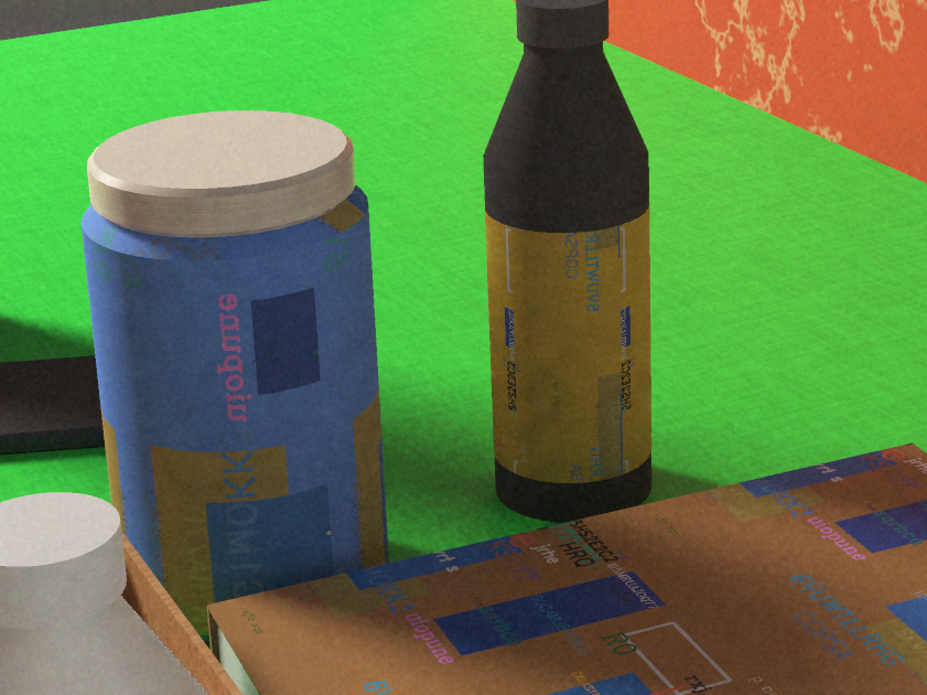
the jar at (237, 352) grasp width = 0.08 m.
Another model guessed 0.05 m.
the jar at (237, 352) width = 0.08 m.
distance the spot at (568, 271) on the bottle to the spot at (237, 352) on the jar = 0.13 m.
